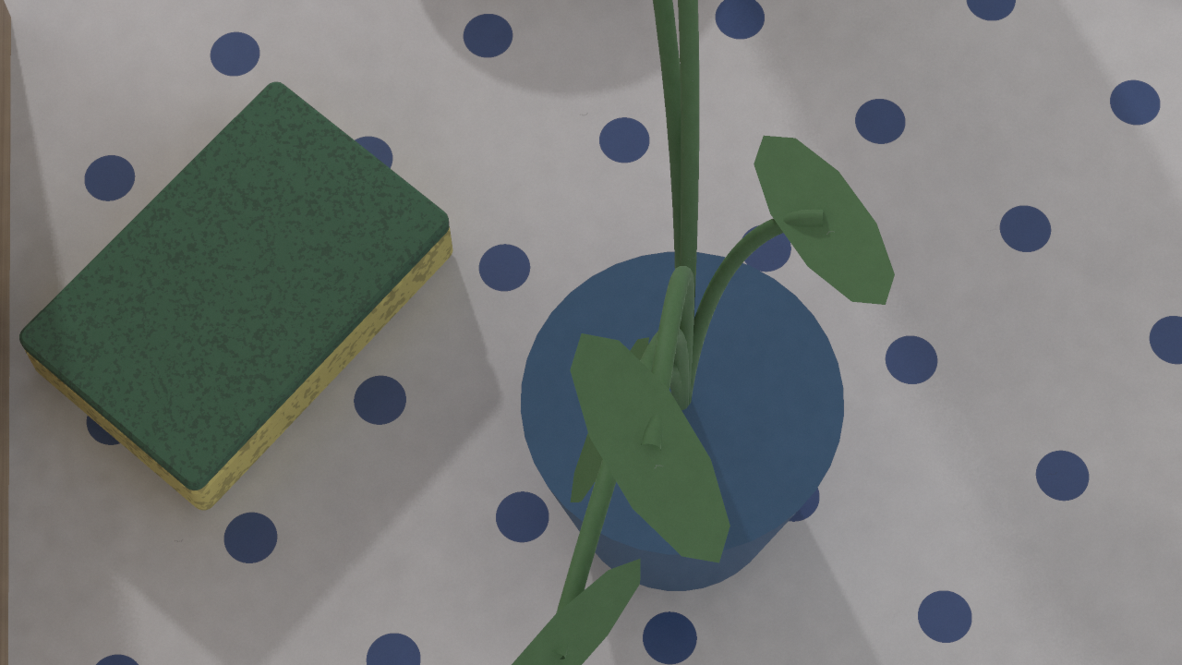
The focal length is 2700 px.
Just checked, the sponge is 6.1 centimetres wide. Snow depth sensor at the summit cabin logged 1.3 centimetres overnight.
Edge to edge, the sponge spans 6.1 centimetres.
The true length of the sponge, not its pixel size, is 9.1 centimetres.
